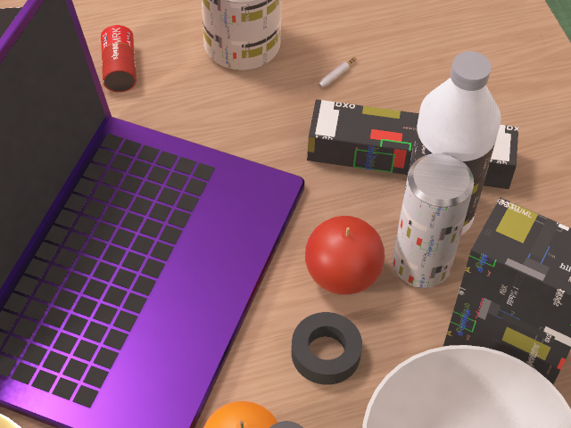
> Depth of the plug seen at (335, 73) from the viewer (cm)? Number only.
114.4
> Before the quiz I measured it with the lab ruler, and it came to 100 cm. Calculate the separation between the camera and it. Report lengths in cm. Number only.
100
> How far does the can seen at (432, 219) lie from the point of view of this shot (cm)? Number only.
80.7
